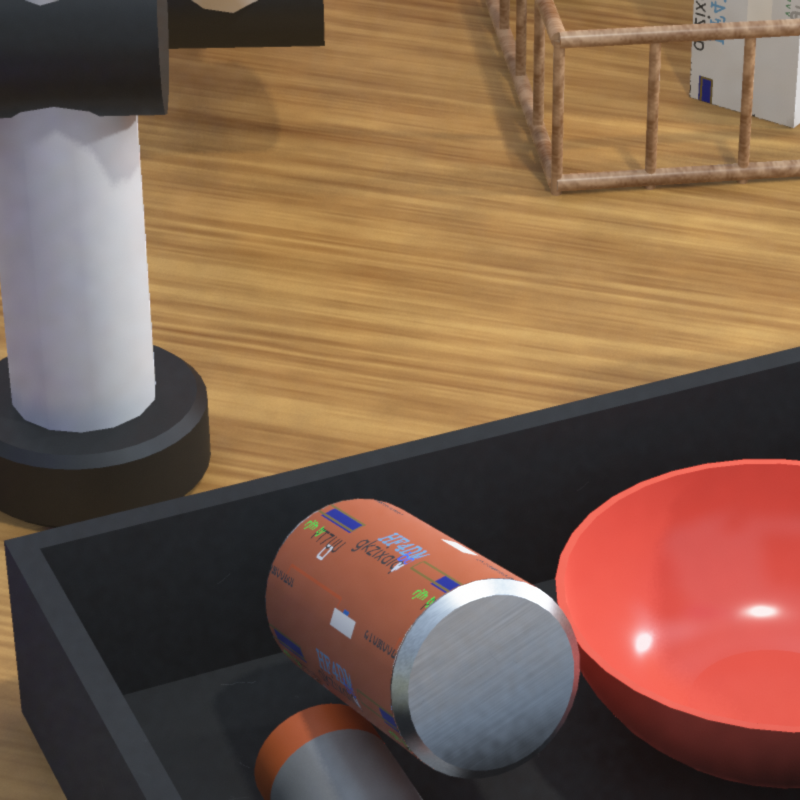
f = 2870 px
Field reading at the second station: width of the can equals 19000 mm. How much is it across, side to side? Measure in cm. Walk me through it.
19000 mm can't be right, so I'll go by the picture.
Distance from the camera ~ 92.9 cm
Endpoints: (366, 718), (476, 553)
Span in the image = sqrt((476 - 366)**2 + (718 - 553)**2) = 198 px
Actual span = distance from the camera * span in the image / focal length = 92.9 * 198 / 2870 = 6.4 cm
